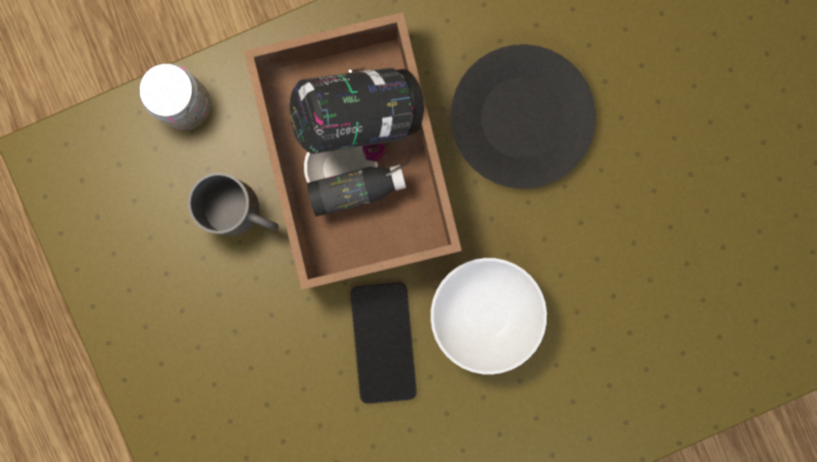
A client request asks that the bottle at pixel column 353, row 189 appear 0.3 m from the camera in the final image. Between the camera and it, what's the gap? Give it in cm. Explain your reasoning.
True span ≈ 11.9 cm
Edge pixels: (310, 199), (402, 176)
Span in the image = sqrt((402 - 310)^2 + (199 - 176)^2) = 95 px
Focal length ≈ 1300 px
Depth = focal length * true span / span in the image = 1300 * 11.9 / 95 = 162.8 cm
